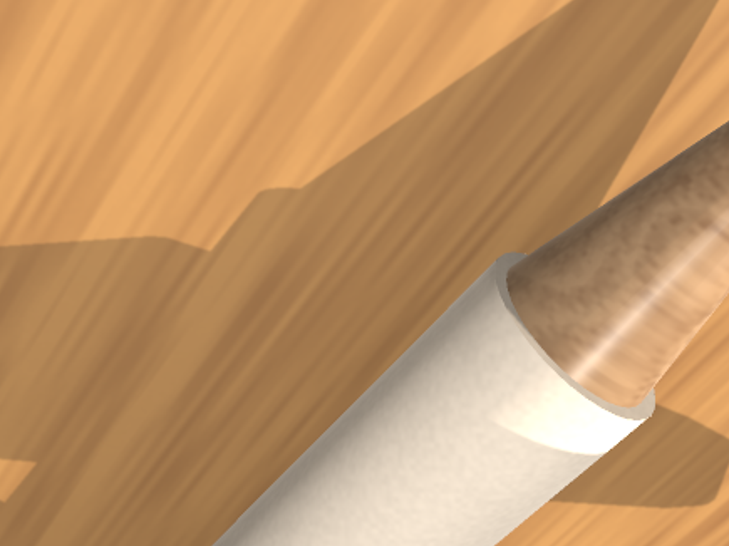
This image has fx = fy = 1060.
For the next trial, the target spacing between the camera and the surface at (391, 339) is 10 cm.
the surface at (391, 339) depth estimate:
10.2 cm
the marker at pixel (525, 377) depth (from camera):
8.3 cm
